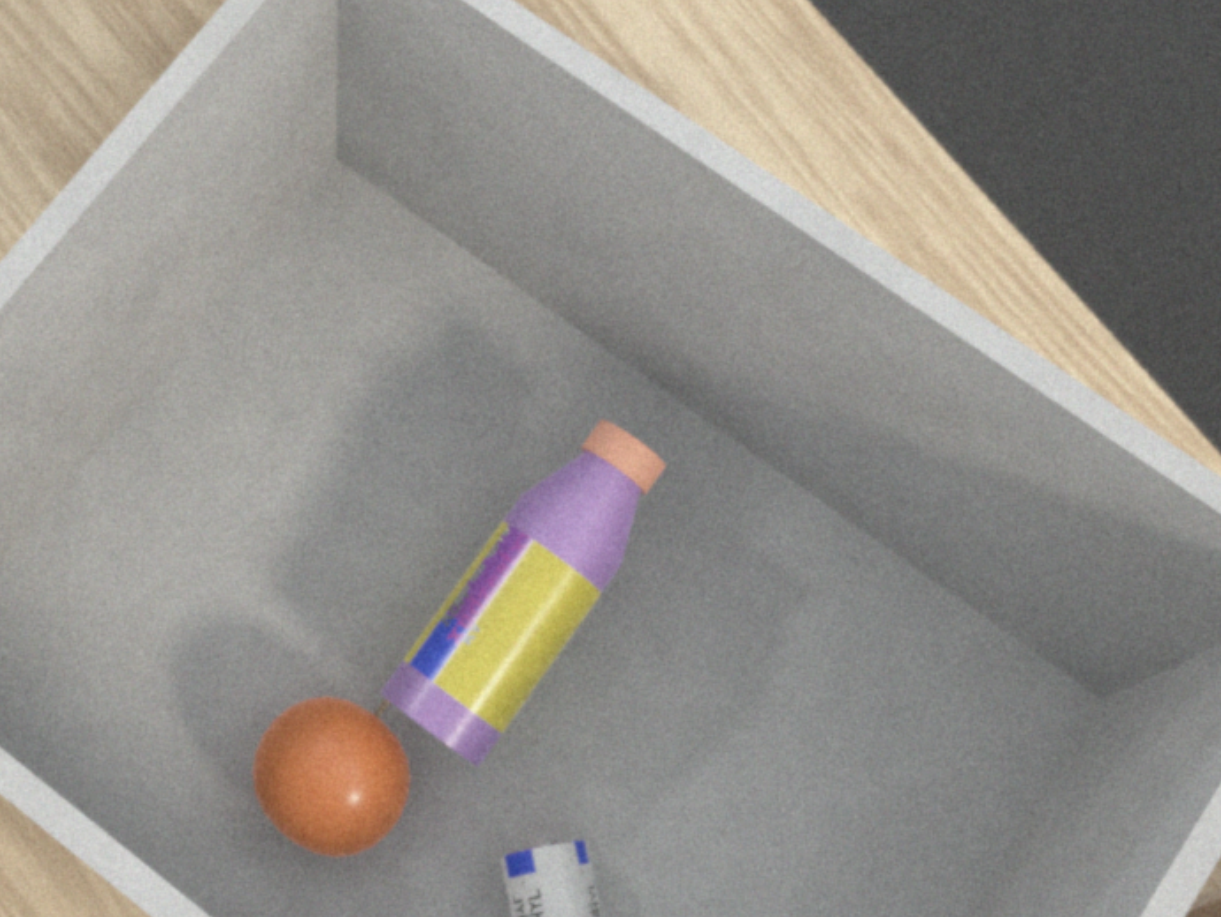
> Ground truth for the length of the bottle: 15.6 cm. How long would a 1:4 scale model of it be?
3.9 cm
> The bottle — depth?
95.4 cm
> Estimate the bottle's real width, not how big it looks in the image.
5.3 cm
